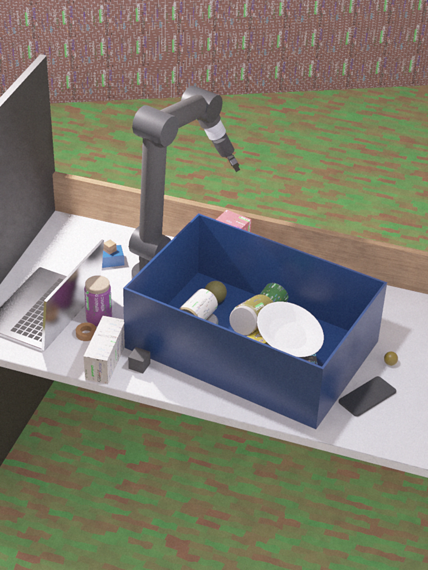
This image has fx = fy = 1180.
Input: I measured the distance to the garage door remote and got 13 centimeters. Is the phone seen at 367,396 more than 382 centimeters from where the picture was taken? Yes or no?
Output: no
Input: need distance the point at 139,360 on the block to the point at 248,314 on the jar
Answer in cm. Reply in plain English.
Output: About 33 centimeters.
